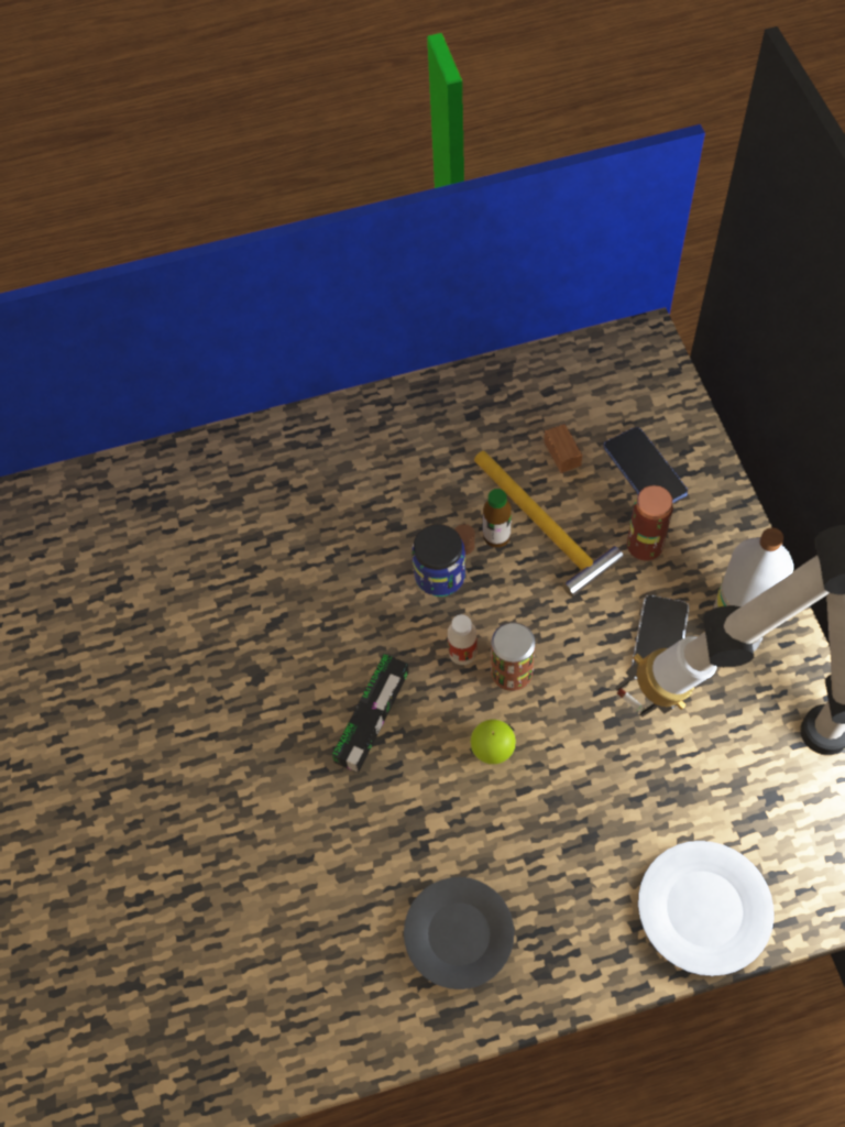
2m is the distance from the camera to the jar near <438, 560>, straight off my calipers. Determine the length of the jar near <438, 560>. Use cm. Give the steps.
Depth = 200.0 cm (given)
Opposite edges: (435, 524), (441, 595)
Size in the image = sqrt((441 - 435)^2 + (595 - 524)^2) = 71 px
Focal length ≈ 1270 px
Physical size = depth * size in the image / focal length = 200.0 * 71 / 1270 = 11.2 cm
